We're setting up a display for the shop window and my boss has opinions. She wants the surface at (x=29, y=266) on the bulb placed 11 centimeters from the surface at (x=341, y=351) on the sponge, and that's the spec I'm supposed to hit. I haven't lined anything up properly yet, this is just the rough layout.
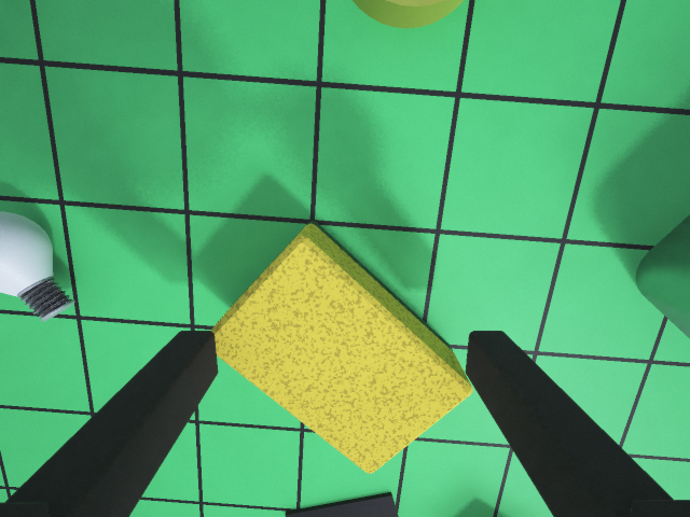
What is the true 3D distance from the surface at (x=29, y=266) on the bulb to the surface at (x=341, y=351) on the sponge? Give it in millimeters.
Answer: 128 millimeters
